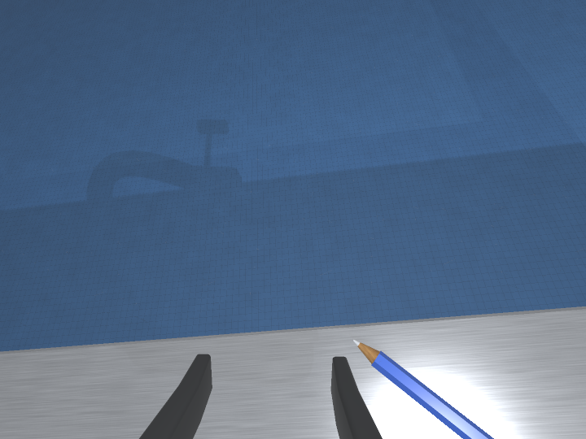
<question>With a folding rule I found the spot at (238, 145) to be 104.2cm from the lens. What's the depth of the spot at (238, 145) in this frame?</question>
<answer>104.2cm</answer>
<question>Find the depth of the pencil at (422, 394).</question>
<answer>15.6cm</answer>
